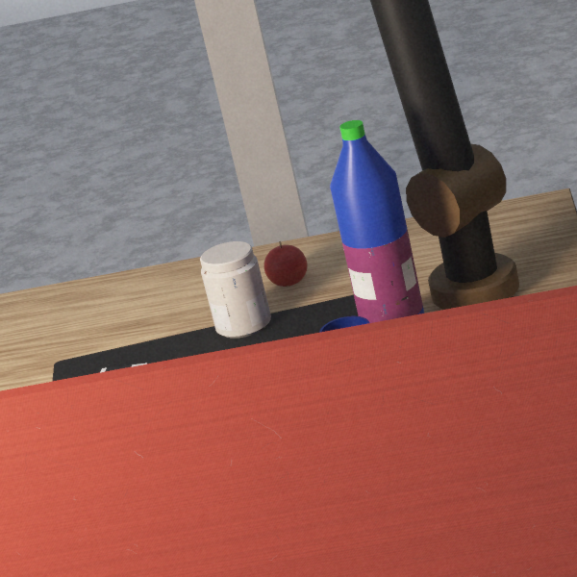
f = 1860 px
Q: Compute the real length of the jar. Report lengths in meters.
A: Roughly 0.13 meters at its longest.
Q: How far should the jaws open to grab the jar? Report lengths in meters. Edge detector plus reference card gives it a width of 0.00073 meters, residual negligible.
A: That 0.00073 meters doesn't fit this picture. I'd estimate 0.08 meters.
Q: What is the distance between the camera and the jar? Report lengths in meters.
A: I'd estimate 2.57 meters.
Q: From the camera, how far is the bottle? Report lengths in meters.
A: Around 2.41 meters.
